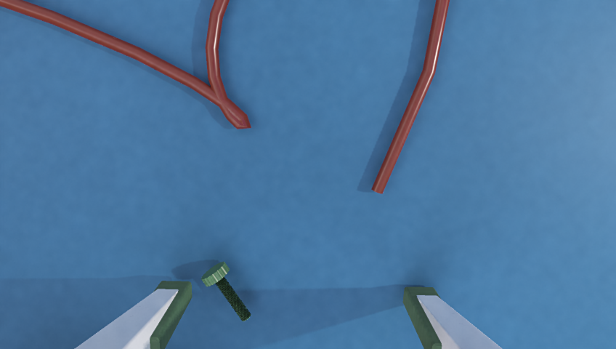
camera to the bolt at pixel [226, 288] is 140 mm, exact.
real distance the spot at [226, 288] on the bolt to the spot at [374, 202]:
65 mm
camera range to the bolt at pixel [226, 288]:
140 mm
